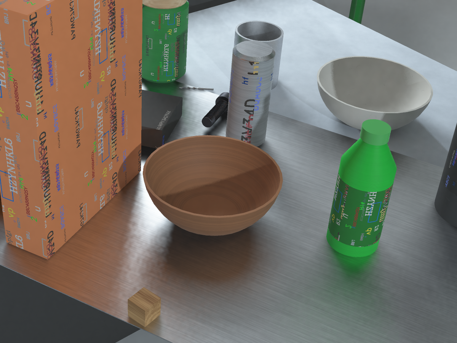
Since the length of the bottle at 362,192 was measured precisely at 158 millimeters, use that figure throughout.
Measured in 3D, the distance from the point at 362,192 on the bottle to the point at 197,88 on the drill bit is 402 millimeters.
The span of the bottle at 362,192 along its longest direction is 158 millimeters.
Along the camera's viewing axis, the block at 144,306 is 745 millimeters out.
